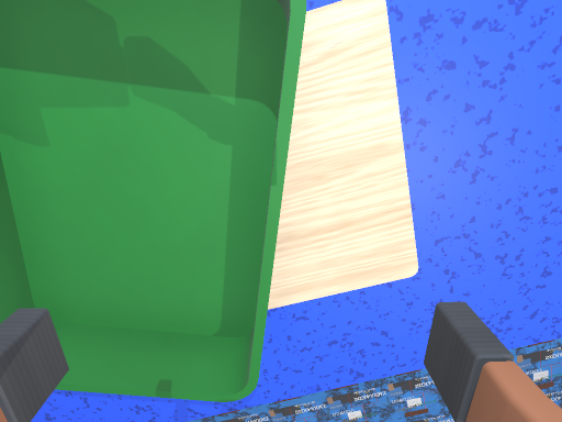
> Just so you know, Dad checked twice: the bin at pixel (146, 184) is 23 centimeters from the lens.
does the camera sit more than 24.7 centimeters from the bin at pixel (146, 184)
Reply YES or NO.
NO
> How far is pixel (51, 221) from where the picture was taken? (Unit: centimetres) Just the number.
24.1
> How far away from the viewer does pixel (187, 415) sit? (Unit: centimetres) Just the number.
33
